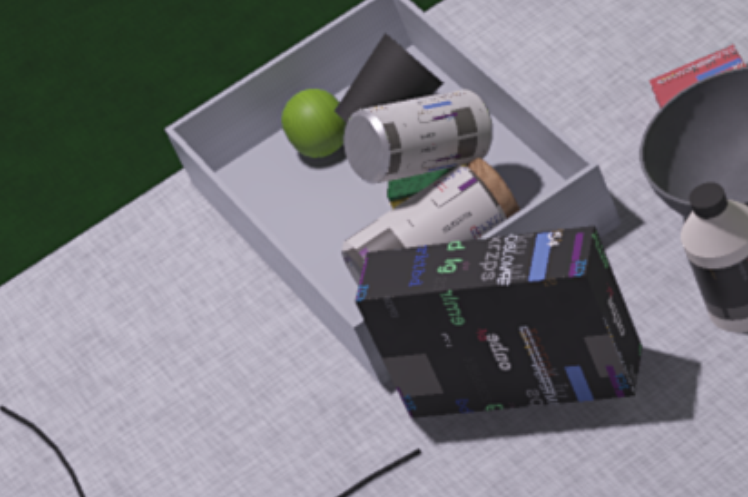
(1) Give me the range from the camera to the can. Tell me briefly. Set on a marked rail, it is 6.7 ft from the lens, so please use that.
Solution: Depth: 6.7 ft.
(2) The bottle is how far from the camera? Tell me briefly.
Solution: That's 6.3 ft.
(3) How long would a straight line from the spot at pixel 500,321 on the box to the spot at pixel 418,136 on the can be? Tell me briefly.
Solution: Straight line: 0.6 ft.
